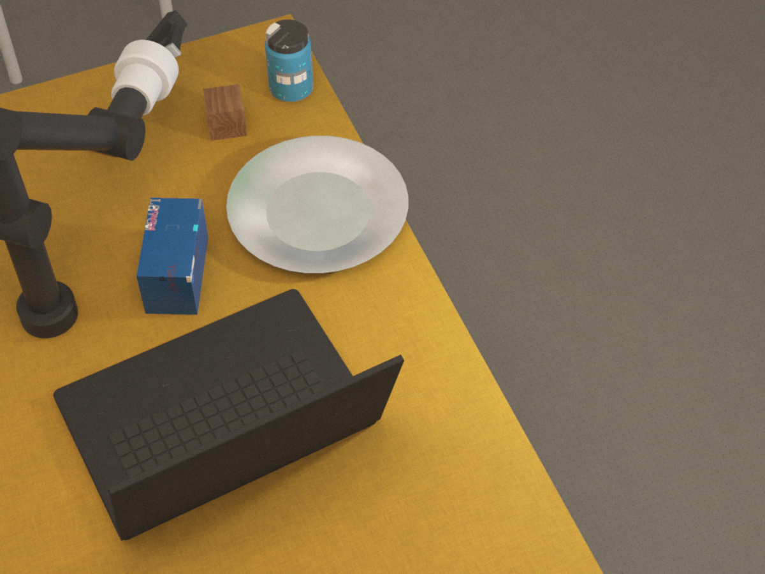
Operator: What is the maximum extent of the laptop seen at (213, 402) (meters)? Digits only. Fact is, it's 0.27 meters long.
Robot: 0.27
